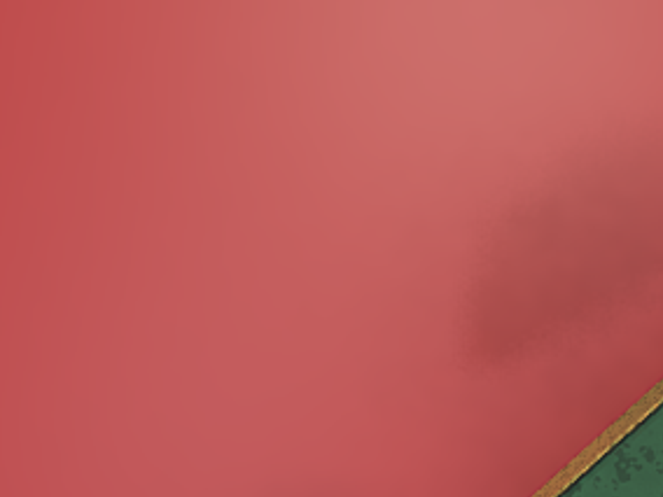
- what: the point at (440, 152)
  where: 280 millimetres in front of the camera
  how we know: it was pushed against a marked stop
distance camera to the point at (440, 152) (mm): 280
